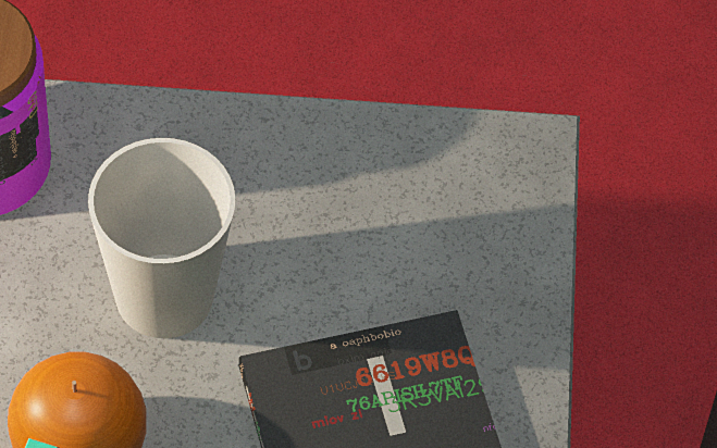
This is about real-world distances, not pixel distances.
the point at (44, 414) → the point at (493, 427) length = 27 cm
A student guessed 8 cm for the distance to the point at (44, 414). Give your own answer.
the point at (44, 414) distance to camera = 182 cm
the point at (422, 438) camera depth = 189 cm
